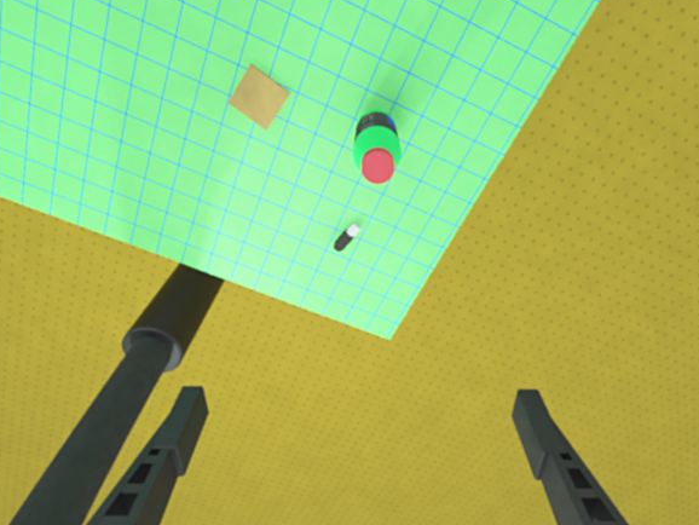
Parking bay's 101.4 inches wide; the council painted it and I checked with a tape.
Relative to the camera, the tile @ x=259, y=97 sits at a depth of 19.4 inches.
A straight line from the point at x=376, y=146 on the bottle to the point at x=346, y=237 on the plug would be 7.4 inches long.
